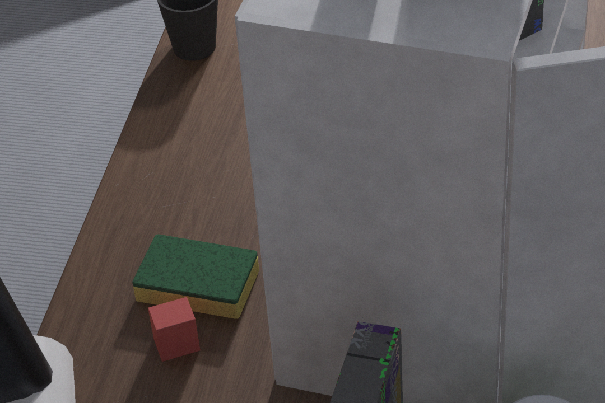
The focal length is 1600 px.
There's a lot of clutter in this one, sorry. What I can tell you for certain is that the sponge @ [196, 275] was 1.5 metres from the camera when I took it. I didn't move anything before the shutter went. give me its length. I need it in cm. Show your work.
Distance from the camera ≈ 150.0 cm, as given
Endpoints: (140, 266), (252, 285)
Size in the image = √((252 - 140)² + (285 - 266)²) = 114 px
True size = distance from the camera · size in the image / focal length = 150.0 · 114 / 1600 = 10.7 cm
